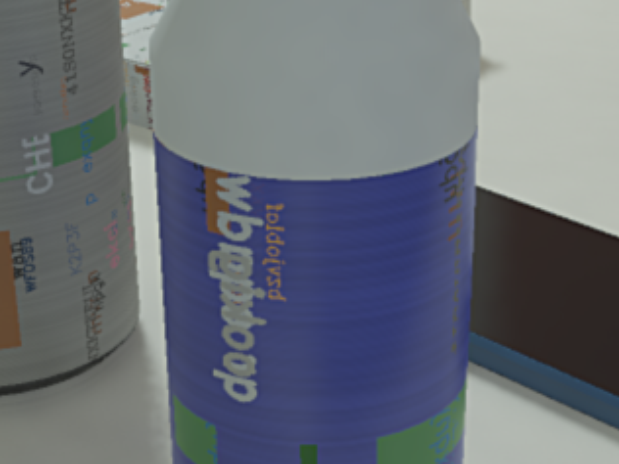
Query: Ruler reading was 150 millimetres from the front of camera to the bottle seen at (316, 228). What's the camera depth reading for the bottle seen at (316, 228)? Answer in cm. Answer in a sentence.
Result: In camera coordinates, the bottle seen at (316, 228) has a depth of 15cm.
